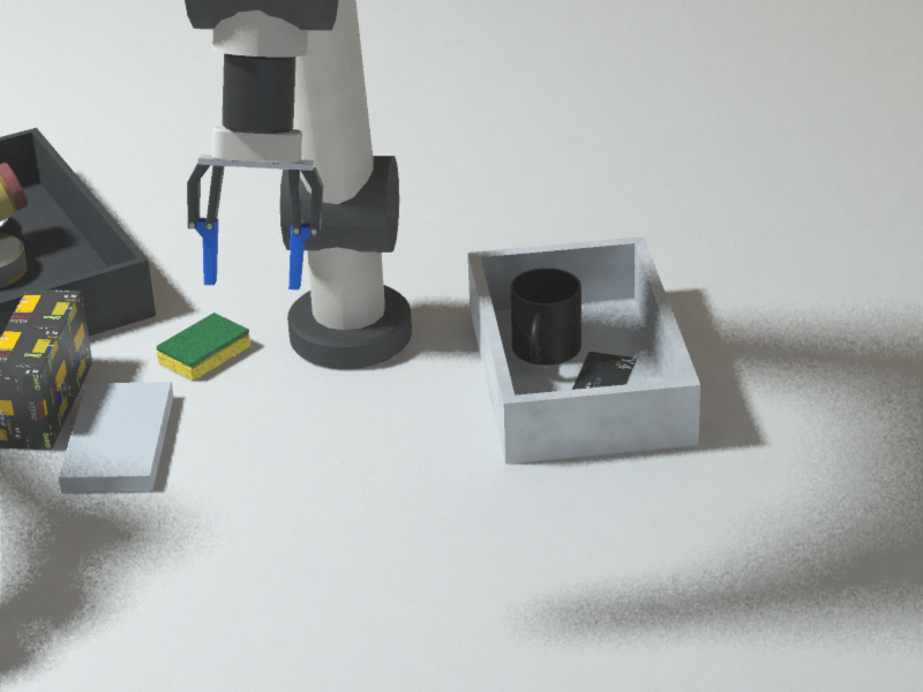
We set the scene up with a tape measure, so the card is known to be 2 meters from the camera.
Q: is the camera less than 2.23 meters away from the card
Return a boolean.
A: true
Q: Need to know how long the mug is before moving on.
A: 0.1 meters
